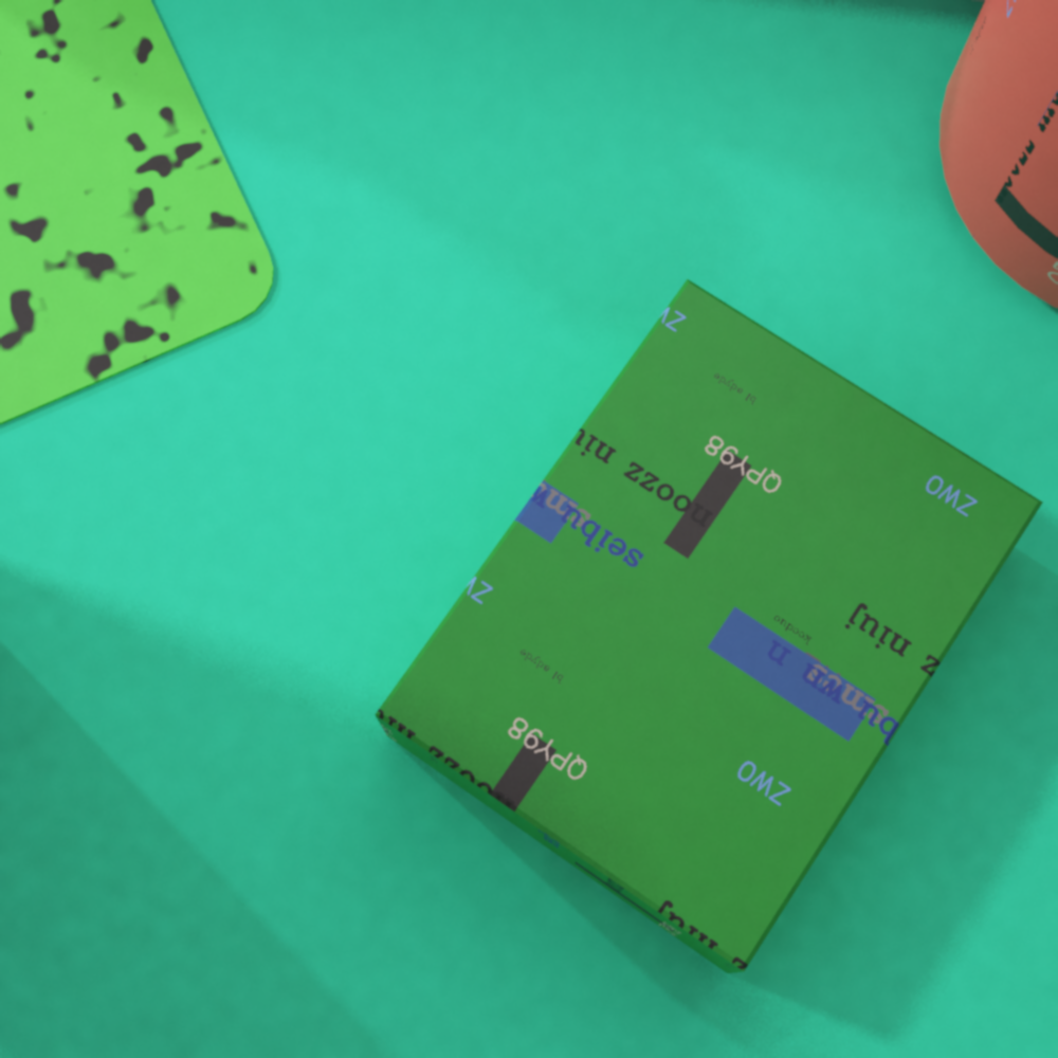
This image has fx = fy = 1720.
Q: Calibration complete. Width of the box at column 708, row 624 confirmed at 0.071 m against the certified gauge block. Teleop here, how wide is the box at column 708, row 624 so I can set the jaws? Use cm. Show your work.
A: Actual size ~ 7.1 cm (as stated)
There's nothing to calculate: the width is 7.1 cm.
